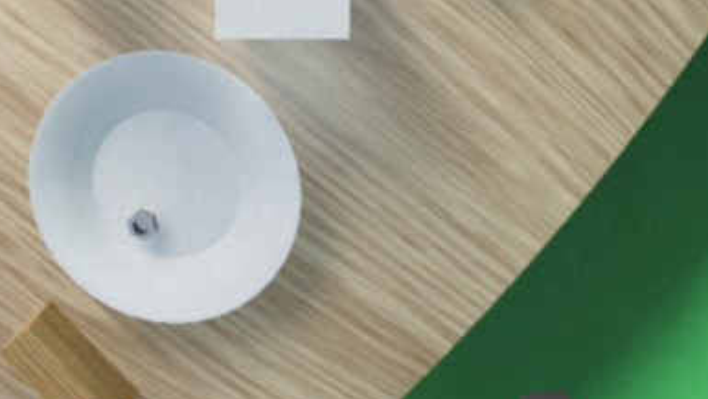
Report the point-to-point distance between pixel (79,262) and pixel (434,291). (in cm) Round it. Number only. 22
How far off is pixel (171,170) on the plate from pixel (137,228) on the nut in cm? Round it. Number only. 4
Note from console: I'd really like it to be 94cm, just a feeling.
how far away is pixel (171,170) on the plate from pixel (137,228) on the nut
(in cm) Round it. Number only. 4
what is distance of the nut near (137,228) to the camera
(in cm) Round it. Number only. 35
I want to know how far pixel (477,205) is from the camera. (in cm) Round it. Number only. 36
